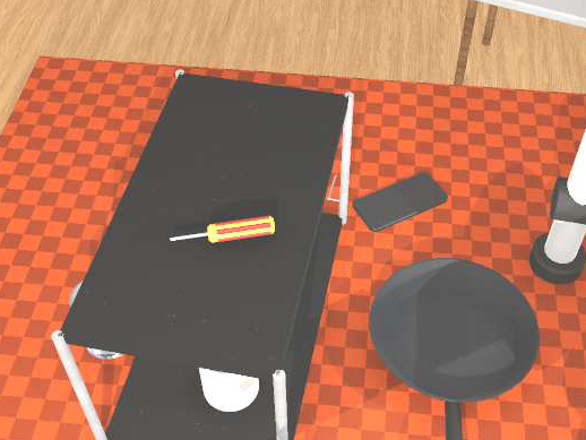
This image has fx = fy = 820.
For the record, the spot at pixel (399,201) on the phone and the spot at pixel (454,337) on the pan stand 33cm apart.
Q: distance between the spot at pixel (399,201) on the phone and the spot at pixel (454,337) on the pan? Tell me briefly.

Straight line: 33cm.

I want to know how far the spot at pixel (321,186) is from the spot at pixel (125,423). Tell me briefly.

Straight line: 51.5cm.

